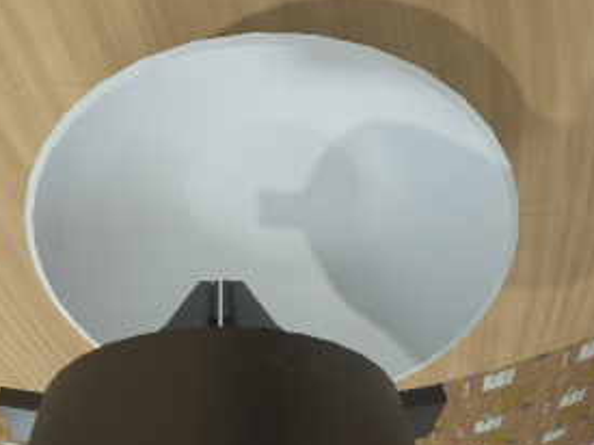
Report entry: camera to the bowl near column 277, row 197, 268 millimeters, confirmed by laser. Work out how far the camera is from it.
Based on your figure, 268 millimeters.
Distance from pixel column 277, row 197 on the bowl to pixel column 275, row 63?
It comes to 91 millimeters.
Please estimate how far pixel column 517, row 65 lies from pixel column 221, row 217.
Straight line: 181 millimeters.
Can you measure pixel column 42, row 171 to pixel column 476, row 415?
Straight line: 2404 millimeters.
